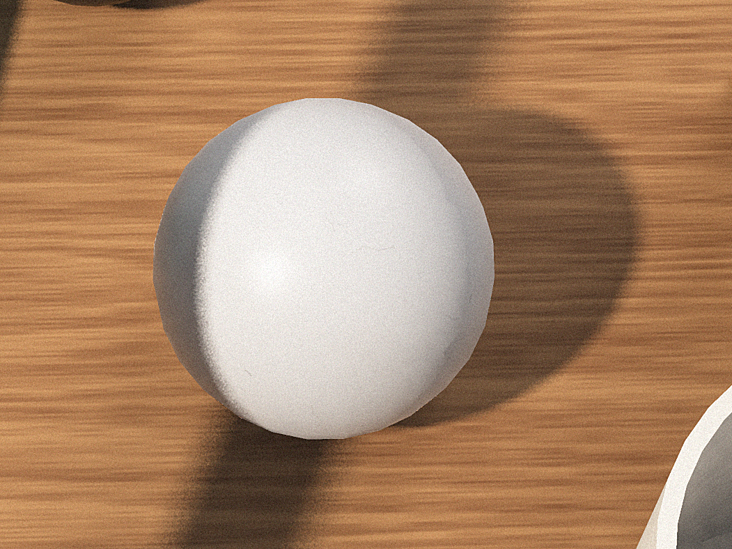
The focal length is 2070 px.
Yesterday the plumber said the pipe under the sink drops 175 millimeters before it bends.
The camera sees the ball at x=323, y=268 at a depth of 373 millimeters.
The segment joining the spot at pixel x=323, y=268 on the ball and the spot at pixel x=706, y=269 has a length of 107 millimeters.
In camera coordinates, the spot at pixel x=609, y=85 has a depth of 461 millimeters.
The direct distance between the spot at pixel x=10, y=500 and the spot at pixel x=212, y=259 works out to 78 millimeters.
